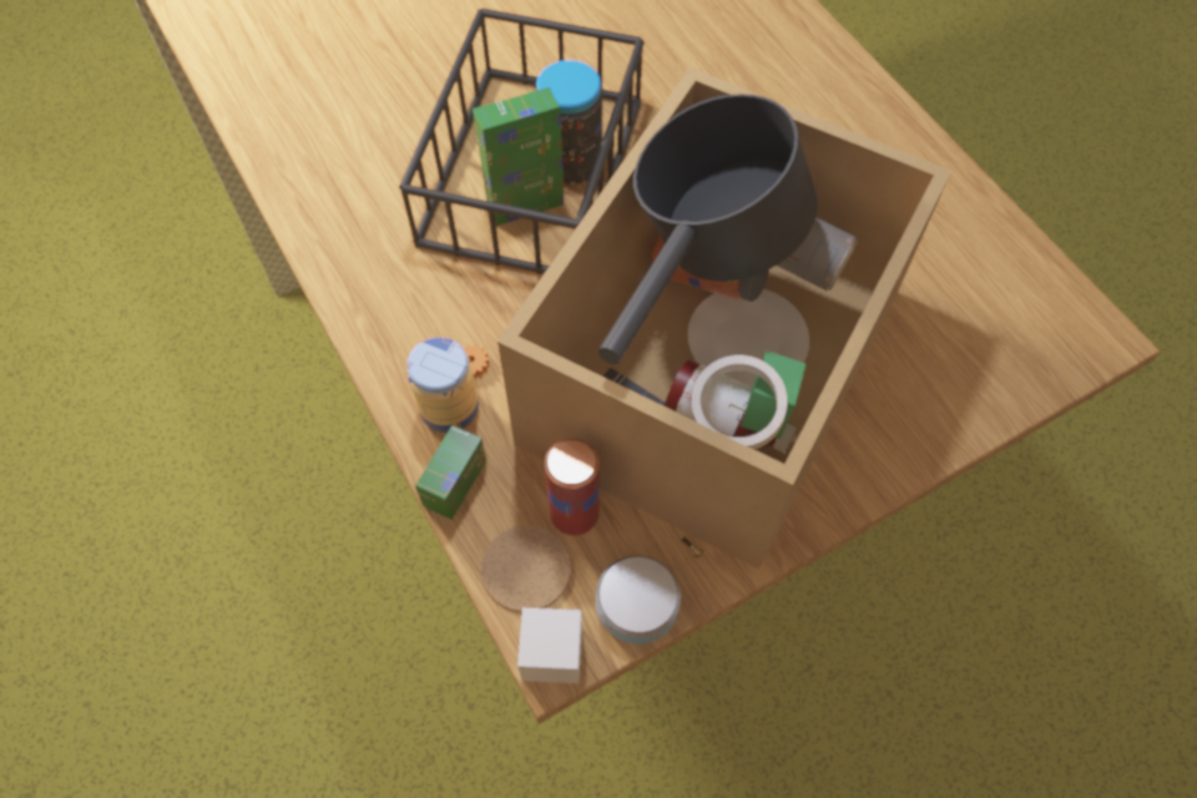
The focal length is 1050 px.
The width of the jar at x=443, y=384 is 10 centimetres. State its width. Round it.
10 centimetres.
